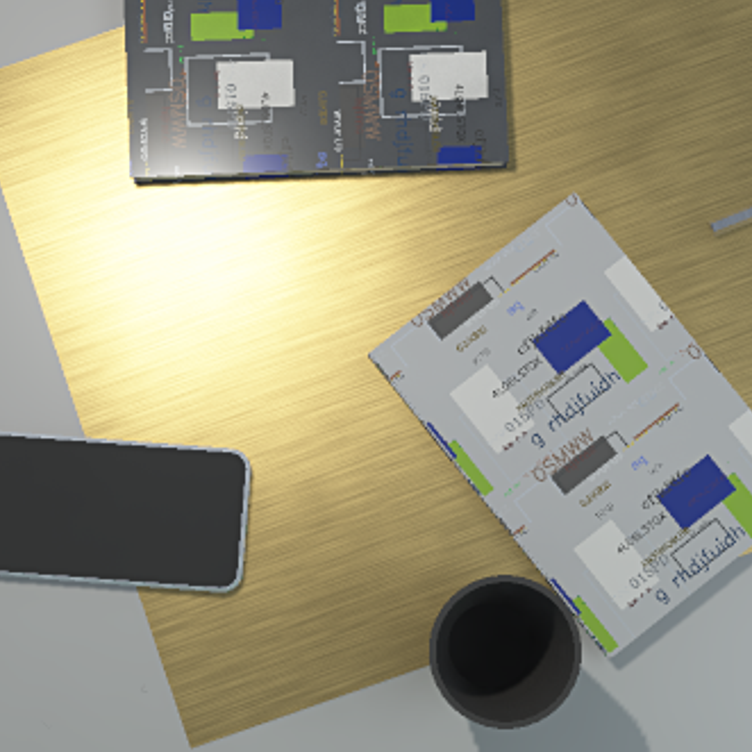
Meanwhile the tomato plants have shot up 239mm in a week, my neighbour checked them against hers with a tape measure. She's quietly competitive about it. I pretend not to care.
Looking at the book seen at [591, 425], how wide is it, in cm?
12.9
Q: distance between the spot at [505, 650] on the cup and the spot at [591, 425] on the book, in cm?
11.7
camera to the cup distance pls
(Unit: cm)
89
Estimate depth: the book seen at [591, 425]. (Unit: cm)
88.9
